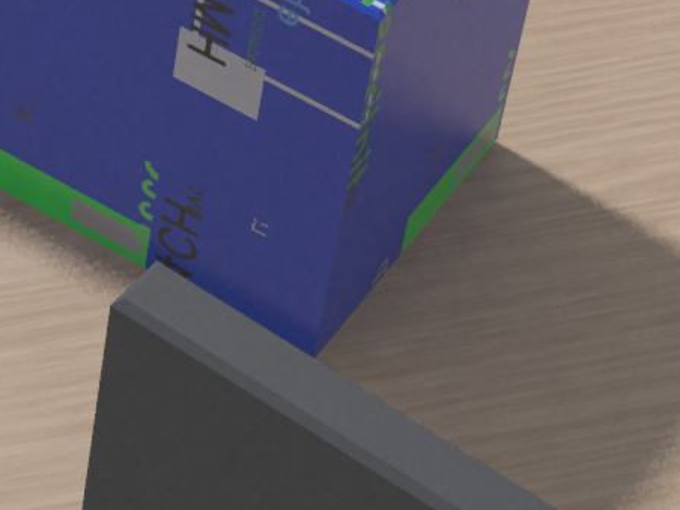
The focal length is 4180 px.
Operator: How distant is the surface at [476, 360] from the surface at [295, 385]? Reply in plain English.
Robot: I get 11.1 inches.
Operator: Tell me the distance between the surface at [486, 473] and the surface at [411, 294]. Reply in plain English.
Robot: The distance is about 11.5 inches.
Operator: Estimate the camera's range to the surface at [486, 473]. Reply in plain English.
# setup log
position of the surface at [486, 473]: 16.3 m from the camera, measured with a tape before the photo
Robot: About 16.3 inches, going by the photo. Is 16.3 m a typo?
